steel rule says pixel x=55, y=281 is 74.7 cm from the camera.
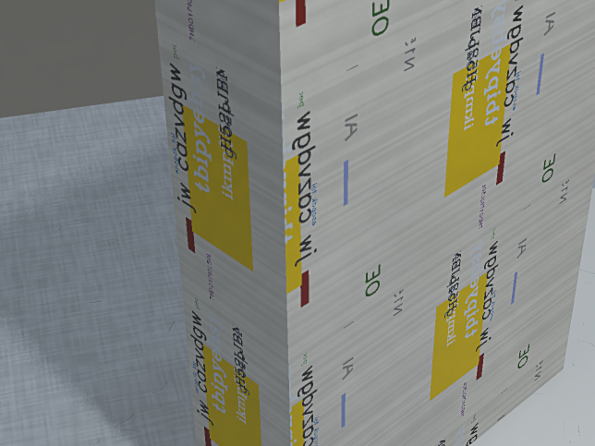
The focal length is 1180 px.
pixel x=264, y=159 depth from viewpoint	42.1 cm
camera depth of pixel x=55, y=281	74.7 cm
